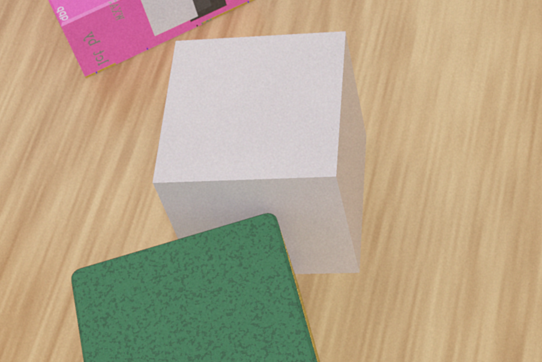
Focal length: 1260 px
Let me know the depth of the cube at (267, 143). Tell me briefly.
Depth: 0.356 m.

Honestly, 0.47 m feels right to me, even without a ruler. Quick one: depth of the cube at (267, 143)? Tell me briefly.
Close to 0.356 m.

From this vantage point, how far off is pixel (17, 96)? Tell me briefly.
Depth: 0.456 m.

